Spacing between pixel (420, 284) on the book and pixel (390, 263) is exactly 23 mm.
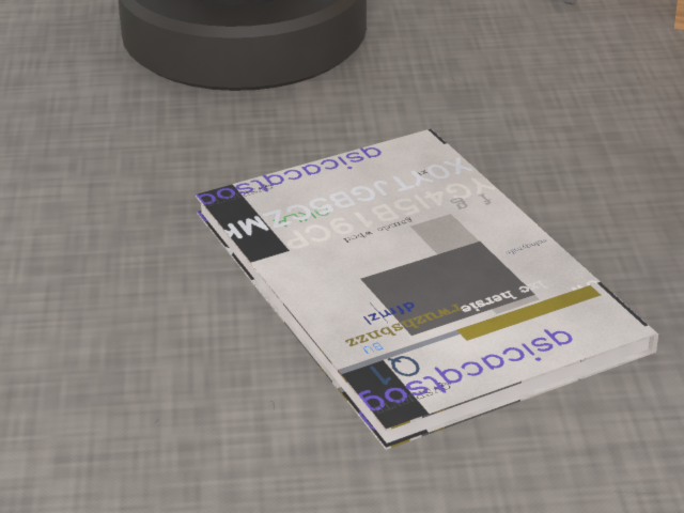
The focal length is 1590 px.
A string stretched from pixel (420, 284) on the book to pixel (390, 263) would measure 23 mm.
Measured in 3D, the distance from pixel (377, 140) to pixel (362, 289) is 160 mm.
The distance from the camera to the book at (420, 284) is 774 mm.
